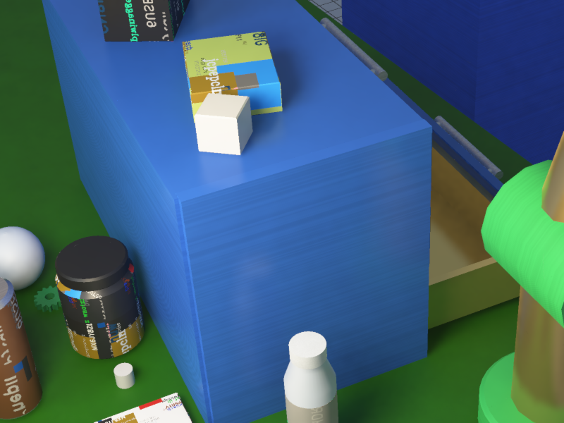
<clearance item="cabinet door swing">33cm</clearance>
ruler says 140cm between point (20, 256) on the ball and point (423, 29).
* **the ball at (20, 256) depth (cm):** 106.7
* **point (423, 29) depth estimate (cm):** 227.8
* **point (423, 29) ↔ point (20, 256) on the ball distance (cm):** 140
